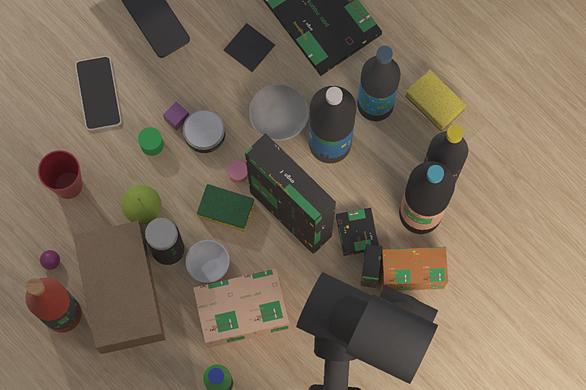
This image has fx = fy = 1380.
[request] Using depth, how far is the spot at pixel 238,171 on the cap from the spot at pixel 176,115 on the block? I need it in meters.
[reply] 0.17 meters.
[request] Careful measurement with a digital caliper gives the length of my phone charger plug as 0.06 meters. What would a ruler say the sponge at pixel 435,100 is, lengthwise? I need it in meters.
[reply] 0.11 meters.
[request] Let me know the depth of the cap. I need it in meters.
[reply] 2.78 meters.
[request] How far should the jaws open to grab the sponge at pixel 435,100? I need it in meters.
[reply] 0.08 meters.
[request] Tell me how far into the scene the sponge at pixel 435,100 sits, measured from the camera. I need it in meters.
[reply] 2.82 meters.
